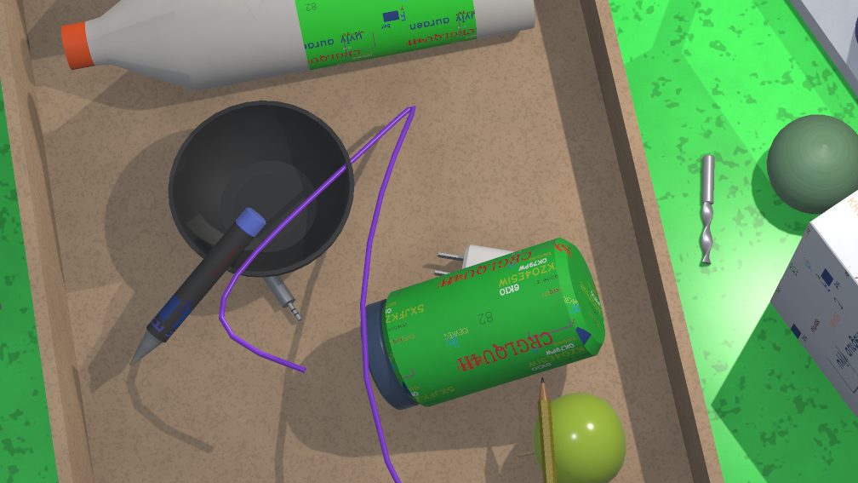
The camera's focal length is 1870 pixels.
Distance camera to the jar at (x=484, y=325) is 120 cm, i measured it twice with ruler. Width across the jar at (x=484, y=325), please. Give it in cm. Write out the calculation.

Distance ≈ 120.0 cm (given)
Opposite edges: (464, 268), (499, 384)
Span in the image = √((499 - 464)² + (384 - 268)²) = 121 px
Real span = distance · span in the image / focal length = 120.0 · 121 / 1870 = 7.8 cm
